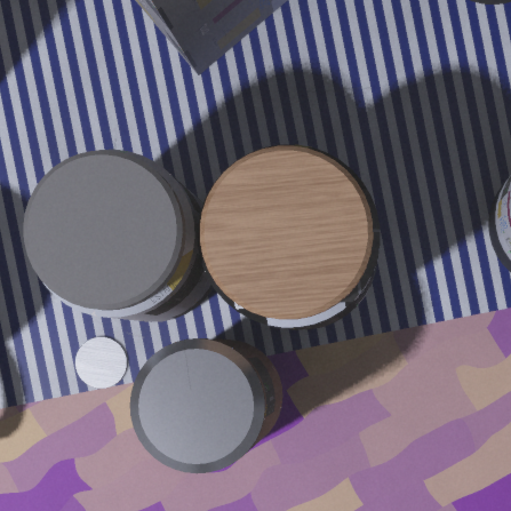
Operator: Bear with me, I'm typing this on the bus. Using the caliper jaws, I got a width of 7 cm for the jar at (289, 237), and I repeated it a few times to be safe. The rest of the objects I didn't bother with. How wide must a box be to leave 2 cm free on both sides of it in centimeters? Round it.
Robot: 11 cm
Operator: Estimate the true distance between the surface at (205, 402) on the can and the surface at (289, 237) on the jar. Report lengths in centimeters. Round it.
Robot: 7 cm
